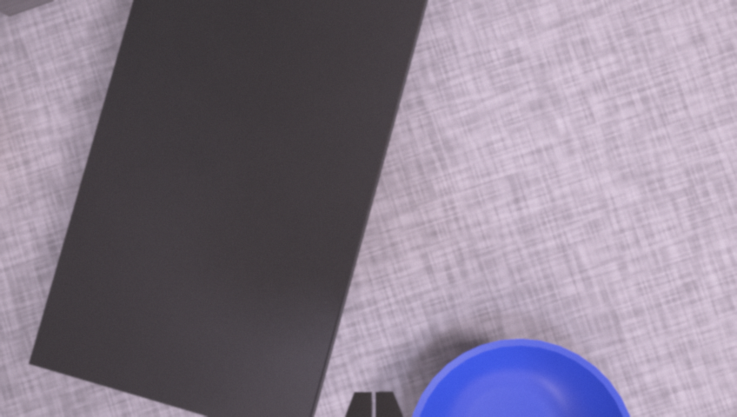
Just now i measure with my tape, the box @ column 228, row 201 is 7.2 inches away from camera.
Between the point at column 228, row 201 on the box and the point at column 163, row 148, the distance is 1.3 inches.
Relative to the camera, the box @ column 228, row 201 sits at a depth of 7.2 inches.
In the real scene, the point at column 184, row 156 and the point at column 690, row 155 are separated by 8.3 inches, point to point.
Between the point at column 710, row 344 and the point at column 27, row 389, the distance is 11.8 inches.
